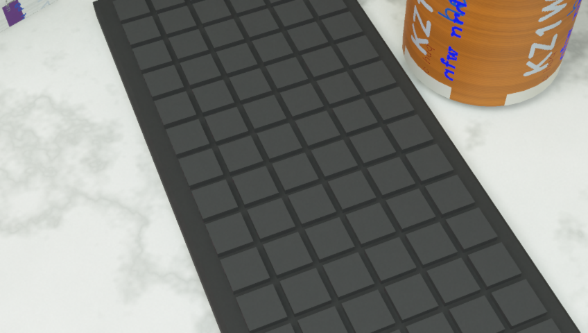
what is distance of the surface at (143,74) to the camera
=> Roughly 41.9 centimeters from the viewpoint.
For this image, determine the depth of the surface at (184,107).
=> Around 40.6 centimeters.
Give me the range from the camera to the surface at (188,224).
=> I'd say 37 centimeters.
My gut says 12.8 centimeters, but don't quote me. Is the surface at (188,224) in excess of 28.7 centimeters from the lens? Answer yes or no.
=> yes
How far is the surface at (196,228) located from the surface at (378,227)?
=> It comes to 7.8 centimeters.
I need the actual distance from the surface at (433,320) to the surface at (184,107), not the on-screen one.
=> About 15.5 centimeters, straight-line.
